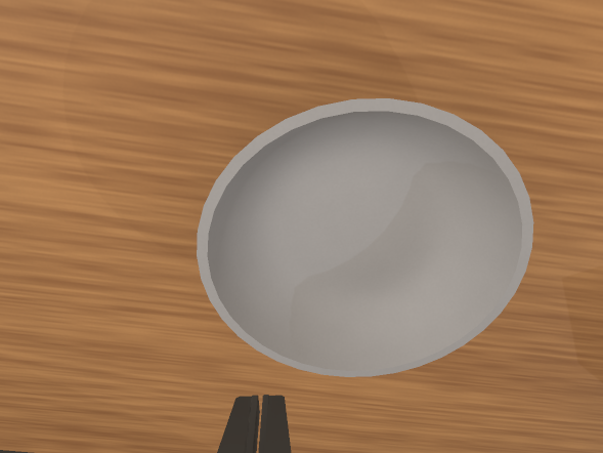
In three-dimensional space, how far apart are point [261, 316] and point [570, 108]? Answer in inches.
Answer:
4.4 inches
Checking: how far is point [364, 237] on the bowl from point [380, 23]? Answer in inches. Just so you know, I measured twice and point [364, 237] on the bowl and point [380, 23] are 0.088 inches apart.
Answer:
It looks closer to 2.5 inches, so I'd double-check that 0.088 inches.
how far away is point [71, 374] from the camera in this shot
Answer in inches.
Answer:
7.6 inches
